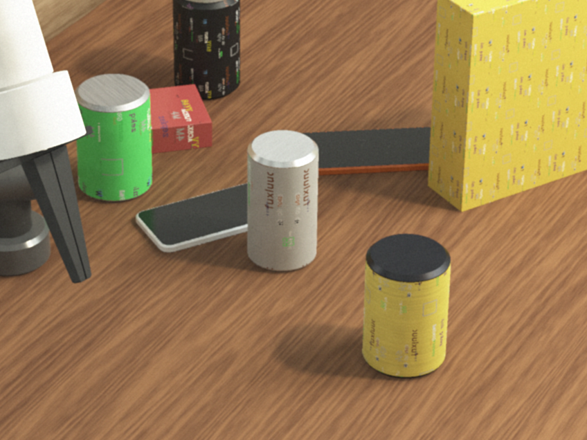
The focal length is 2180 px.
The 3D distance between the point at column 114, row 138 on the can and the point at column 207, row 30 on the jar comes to 0.23 m.
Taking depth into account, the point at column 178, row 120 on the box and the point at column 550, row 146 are 0.38 m apart.
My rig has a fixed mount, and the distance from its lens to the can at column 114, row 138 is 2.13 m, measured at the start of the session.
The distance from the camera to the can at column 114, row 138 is 2.13 m.
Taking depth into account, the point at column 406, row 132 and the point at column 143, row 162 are 0.29 m apart.
